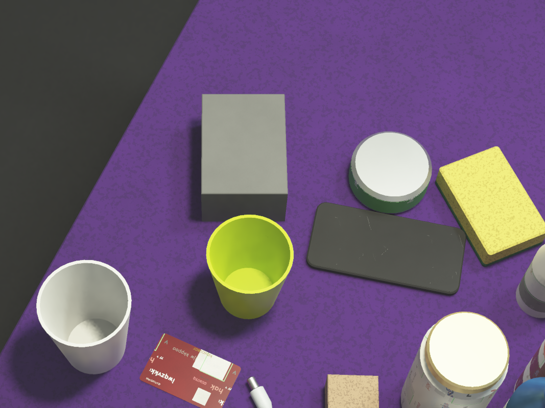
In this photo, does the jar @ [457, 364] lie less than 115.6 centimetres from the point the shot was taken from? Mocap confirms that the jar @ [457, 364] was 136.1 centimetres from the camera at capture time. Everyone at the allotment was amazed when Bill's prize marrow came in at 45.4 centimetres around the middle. No
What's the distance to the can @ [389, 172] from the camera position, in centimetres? ~165.2 centimetres
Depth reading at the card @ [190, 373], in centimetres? ~155.1 centimetres
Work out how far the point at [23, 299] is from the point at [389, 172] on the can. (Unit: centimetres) ~147.3 centimetres
